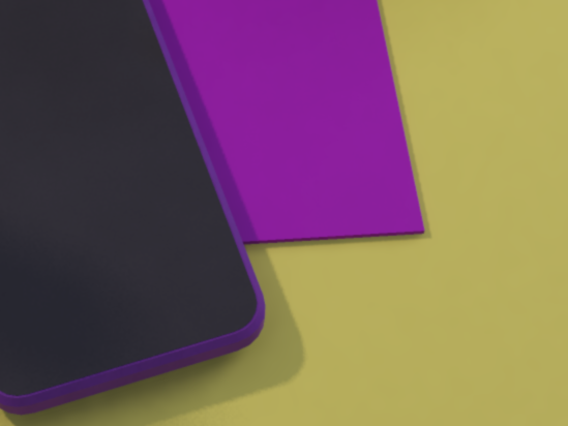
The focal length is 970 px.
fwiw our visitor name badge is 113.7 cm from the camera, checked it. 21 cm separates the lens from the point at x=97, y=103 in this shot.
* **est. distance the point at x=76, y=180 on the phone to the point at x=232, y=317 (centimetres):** 4.5
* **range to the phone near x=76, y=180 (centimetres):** 19.9
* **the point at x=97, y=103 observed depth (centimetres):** 21
